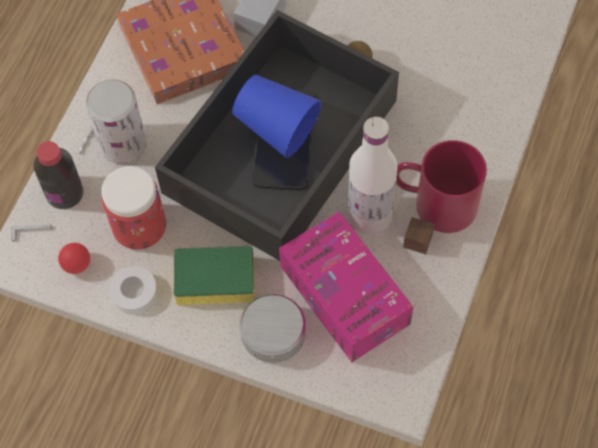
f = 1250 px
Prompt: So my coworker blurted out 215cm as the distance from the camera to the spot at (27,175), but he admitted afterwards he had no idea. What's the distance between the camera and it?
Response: The z-distance from the camera to the spot at (27,175) is 282cm.

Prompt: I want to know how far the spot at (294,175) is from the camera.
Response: The distance from the camera to the spot at (294,175) is 172cm.

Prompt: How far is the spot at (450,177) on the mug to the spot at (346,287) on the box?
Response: Measured point to point, the spot at (450,177) on the mug and the spot at (346,287) on the box are 24cm apart.

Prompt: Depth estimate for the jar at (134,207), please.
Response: Seen from the camera, the jar at (134,207) lies at a depth of 159cm.

